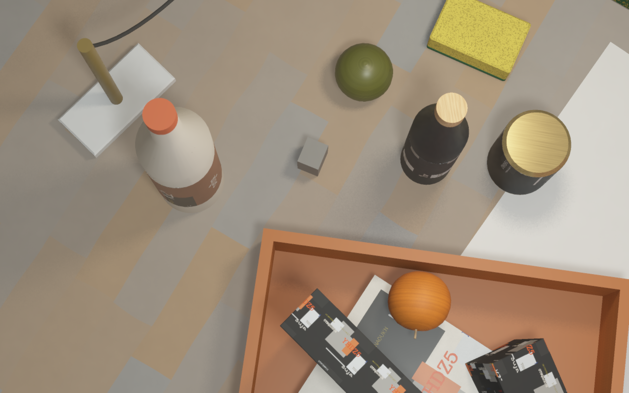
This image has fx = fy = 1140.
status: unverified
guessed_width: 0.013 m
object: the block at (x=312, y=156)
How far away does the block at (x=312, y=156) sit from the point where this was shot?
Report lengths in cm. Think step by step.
True size ≈ 2.7 cm
Edges: (301, 152), (323, 161)
Apparent size = sqrt((323 - 301)^2 + (161 - 152)^2) = 24 px
Distance from the camera = focal length * true size / apparent size = 1140 * 2.7 / 24 = 128.2 cm
